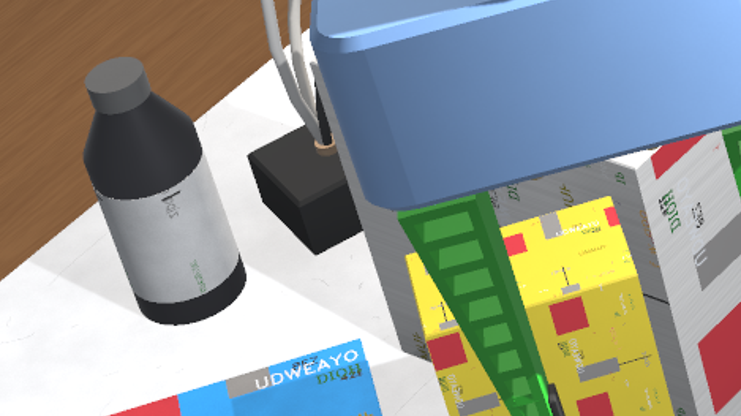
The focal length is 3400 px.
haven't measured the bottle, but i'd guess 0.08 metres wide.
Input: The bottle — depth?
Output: Somewhere near 1.69 metres.
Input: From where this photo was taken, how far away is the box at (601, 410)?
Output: It's roughly 1.45 metres from the lens.
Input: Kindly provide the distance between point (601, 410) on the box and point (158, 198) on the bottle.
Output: I get 0.34 metres.
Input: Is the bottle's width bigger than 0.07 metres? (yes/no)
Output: No.
